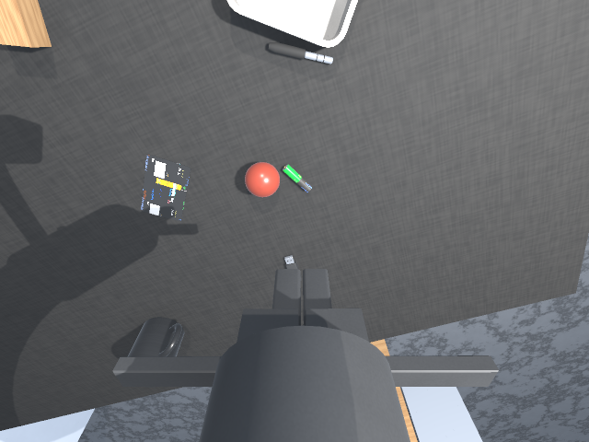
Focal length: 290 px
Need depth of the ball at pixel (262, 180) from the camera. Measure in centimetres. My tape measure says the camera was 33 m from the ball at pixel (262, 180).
33 m can't be right. It looks like about 33.4 centimeters.
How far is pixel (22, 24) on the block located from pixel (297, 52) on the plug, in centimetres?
25.3 centimeters
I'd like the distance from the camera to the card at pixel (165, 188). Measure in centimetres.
38.1 centimeters
